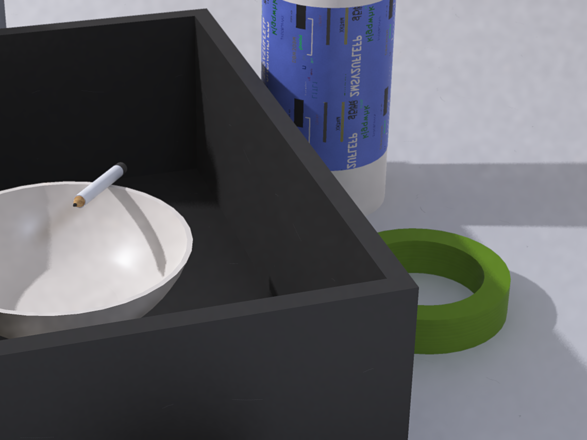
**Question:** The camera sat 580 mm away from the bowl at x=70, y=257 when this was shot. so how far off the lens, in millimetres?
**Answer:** 580 mm

